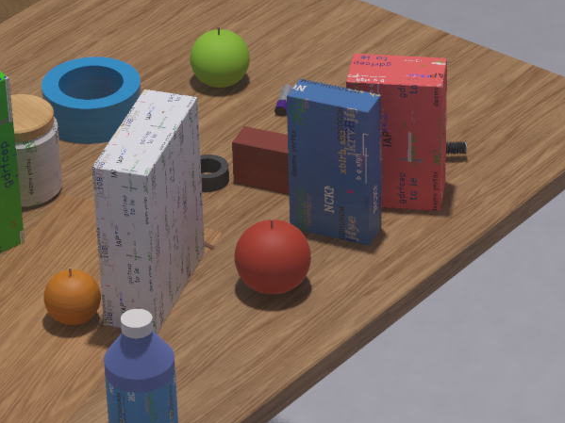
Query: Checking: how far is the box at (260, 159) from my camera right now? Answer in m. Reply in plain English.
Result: I'd say 2.99 m.
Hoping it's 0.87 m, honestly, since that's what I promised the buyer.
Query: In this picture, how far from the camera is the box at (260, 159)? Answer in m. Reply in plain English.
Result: I'd say 2.99 m.
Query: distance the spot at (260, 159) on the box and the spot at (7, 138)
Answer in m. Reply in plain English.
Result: roughly 0.3 m
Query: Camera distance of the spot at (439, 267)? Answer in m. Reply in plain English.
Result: 2.89 m.
